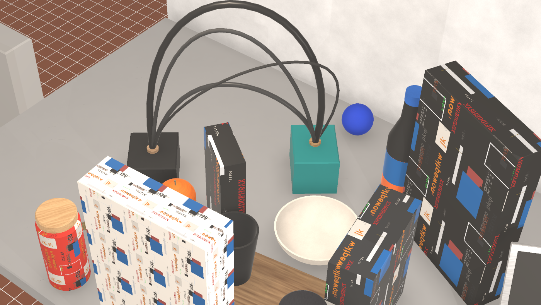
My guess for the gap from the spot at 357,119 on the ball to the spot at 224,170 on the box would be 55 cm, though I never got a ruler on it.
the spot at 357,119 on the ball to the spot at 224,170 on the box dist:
37.3 cm
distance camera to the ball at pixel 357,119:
147.3 cm
